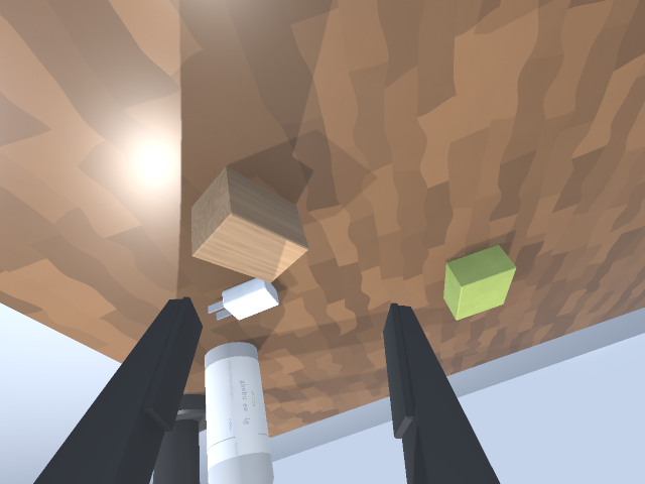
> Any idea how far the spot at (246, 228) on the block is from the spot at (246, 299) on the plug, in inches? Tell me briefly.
Around 4.1 in.
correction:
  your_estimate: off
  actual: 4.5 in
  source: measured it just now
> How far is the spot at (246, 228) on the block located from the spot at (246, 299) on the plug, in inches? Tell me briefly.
I get 4.5 in.
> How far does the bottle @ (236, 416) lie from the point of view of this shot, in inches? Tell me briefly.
Depth: 12.8 in.
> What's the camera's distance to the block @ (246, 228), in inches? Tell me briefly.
Depth: 7.8 in.
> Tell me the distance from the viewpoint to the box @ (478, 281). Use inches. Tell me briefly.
13.5 in from the camera.
